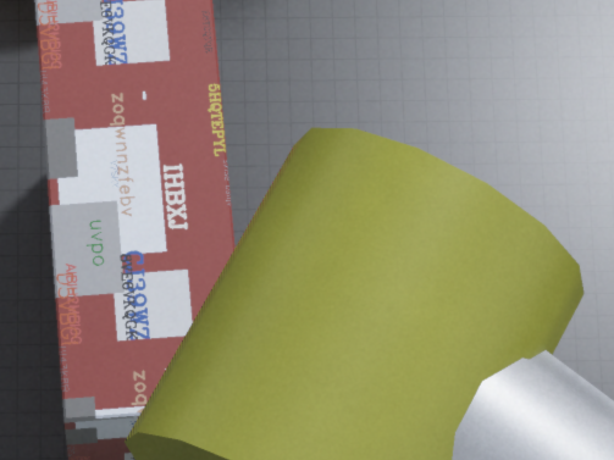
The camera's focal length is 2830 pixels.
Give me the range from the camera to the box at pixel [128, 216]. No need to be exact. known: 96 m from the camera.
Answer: 96 m can't be right. It looks like about 96 centimeters.
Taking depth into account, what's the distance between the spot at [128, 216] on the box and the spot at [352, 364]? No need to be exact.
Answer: approx. 36 centimeters
